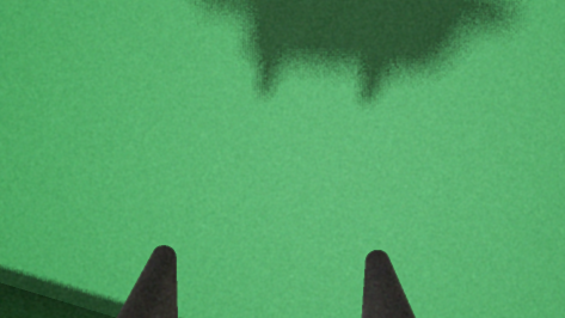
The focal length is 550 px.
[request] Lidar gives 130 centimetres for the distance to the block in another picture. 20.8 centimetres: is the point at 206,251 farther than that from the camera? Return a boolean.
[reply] true
